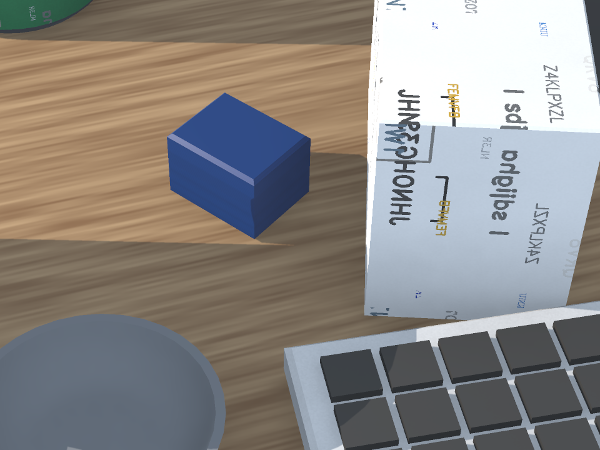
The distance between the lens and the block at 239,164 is 0.472 m.
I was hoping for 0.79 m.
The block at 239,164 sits 0.472 m from the camera.
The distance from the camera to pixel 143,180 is 0.507 m.
